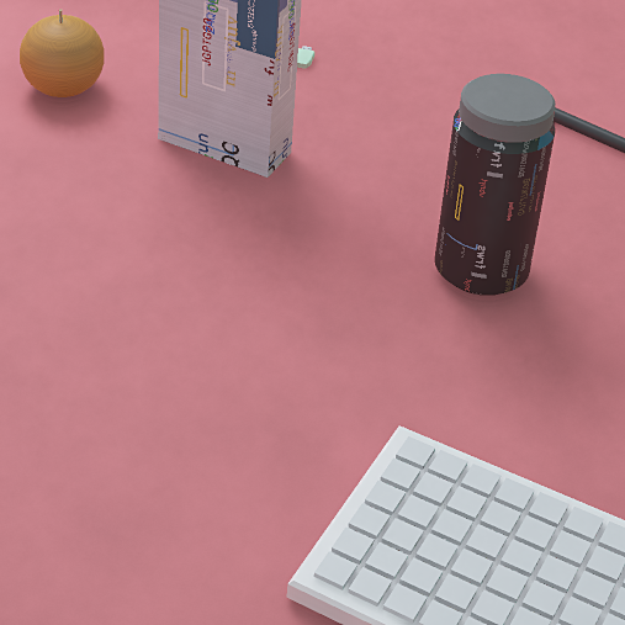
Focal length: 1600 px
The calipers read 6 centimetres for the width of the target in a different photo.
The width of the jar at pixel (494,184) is 5.8 centimetres.
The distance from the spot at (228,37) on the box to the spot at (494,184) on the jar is 21.1 centimetres.
